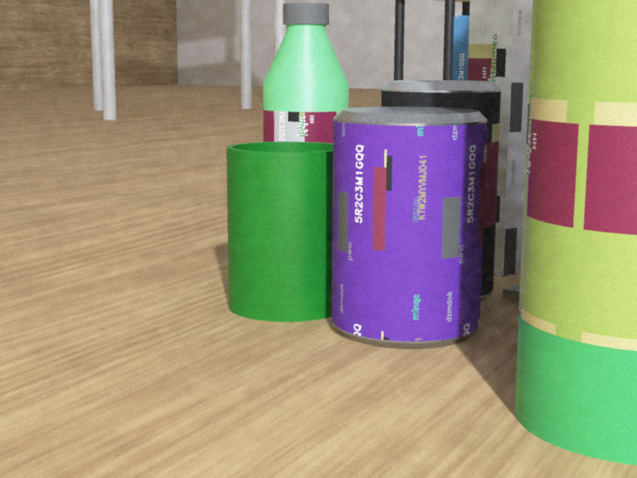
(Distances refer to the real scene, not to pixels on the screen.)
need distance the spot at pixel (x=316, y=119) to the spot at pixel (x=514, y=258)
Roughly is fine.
15 cm.
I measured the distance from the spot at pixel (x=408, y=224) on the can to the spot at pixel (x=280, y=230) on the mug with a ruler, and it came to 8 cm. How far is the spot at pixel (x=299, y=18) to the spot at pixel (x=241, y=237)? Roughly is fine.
18 cm.
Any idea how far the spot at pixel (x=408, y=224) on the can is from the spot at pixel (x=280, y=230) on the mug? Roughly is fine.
8 cm.
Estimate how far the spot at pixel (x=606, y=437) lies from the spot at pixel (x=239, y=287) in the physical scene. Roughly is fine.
23 cm.
